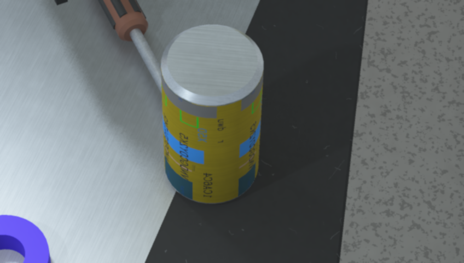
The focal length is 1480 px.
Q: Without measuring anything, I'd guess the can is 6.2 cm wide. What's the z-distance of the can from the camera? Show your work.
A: Physical size ≈ 6.4 cm
Edge pixels: (162, 114), (260, 114)
Apparent size = 260 − 162 = 98 px
Distance = focal length × physical size ÷ apparent size = 1480 × 6.4 ÷ 98 = 96.7 cm
